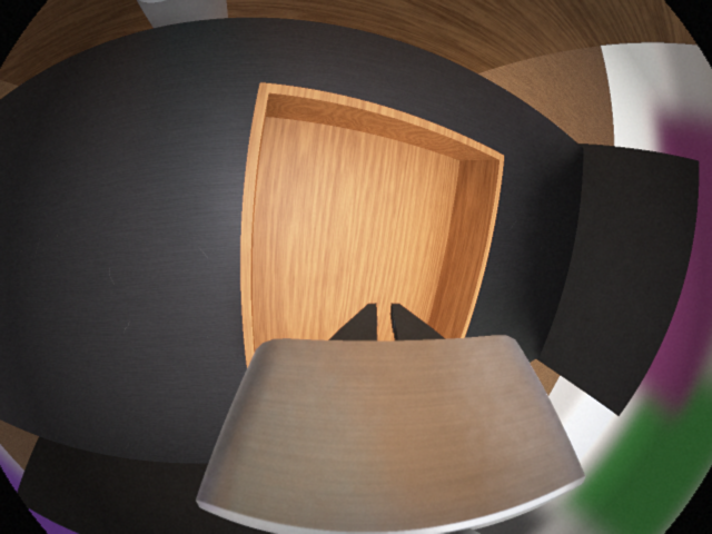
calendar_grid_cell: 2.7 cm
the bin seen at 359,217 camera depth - 22.4 cm.
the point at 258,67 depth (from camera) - 15.3 cm.
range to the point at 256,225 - 19.3 cm.
